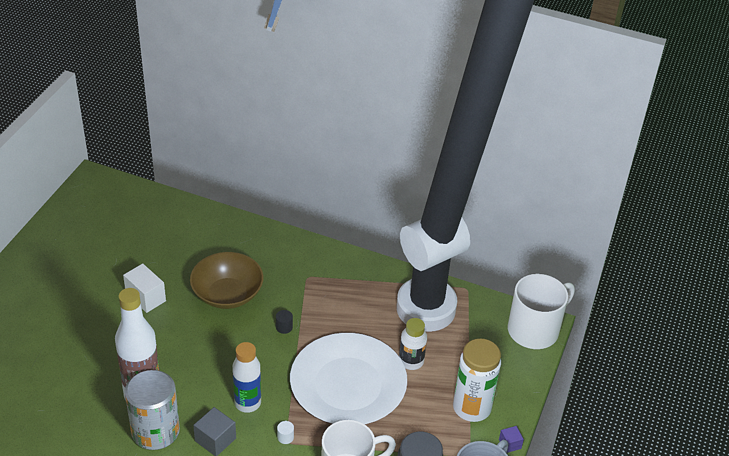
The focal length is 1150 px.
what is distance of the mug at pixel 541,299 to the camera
Roughly 7 ft.

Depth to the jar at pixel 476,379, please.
Roughly 6 ft.

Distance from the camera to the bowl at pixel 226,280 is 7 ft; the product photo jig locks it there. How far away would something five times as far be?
35 ft.

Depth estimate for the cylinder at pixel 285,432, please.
Roughly 6 ft.

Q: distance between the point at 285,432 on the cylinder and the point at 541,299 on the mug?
Roughly 2 ft.

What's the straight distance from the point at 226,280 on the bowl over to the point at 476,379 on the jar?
Roughly 2 ft.

